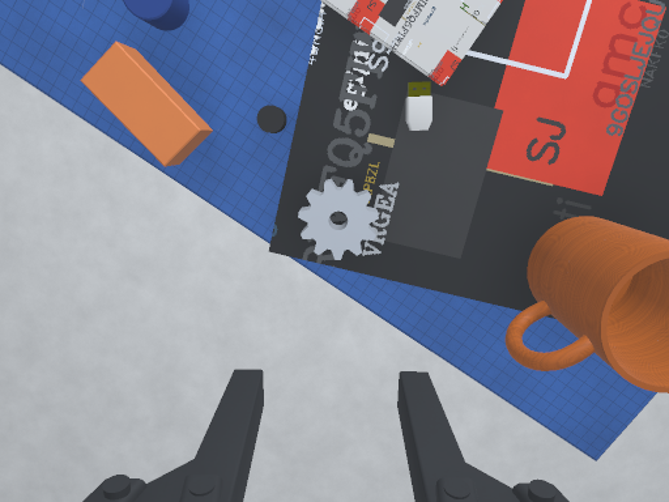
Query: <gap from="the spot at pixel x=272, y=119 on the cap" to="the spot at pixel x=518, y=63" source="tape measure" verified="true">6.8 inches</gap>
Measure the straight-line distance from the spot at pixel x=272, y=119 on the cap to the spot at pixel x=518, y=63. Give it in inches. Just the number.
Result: 6.8
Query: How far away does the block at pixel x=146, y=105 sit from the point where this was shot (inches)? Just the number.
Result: 13.8
